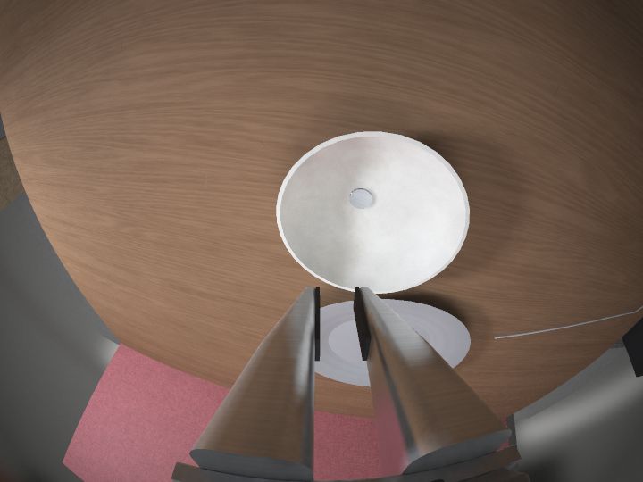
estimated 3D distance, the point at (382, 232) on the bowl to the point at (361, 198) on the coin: 3.9 cm
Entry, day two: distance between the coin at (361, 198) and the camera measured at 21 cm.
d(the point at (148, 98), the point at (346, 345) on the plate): 37.6 cm
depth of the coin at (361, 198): 21 cm
